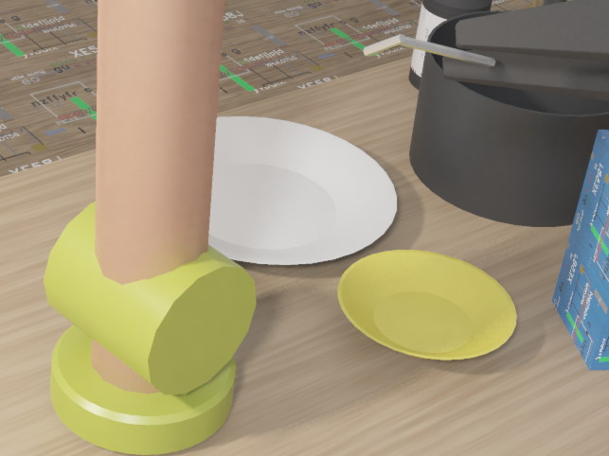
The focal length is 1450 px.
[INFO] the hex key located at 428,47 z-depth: 82.2 cm
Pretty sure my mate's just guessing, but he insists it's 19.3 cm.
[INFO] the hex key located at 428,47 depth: 82.2 cm
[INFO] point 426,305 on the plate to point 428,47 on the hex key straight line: 38 cm
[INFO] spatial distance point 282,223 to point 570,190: 25.5 cm
